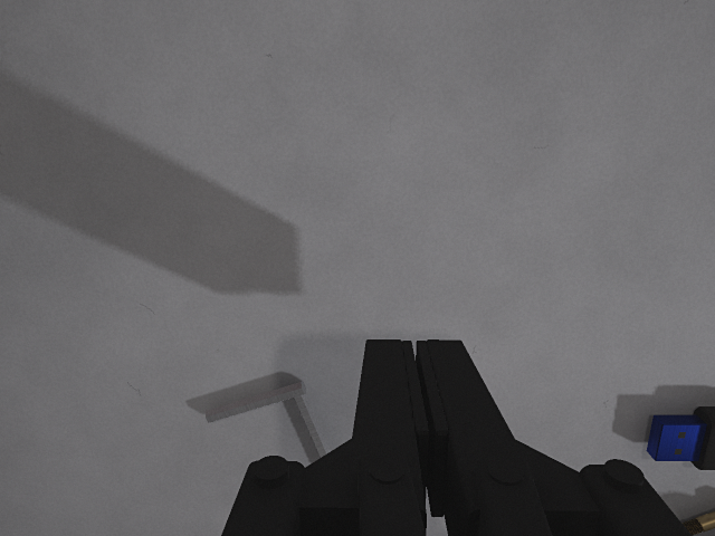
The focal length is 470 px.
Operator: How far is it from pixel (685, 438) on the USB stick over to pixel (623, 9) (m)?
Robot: 0.109 meters.
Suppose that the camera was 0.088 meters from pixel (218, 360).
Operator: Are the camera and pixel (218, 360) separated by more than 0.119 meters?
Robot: No.
